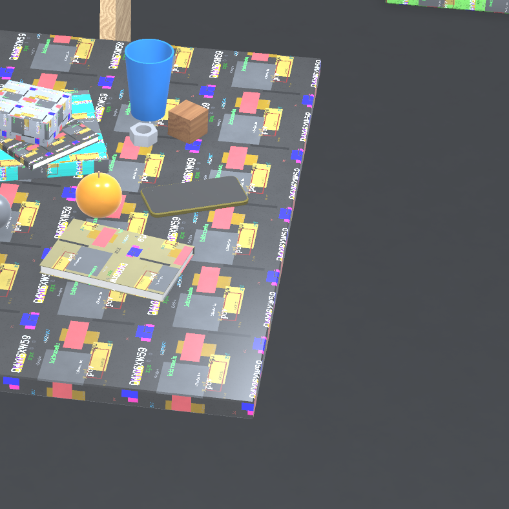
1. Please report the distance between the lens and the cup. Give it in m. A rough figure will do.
4.1 metres
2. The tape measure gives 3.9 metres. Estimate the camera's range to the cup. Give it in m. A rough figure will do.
3.9 metres
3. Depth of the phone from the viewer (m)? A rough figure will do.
3.8 metres
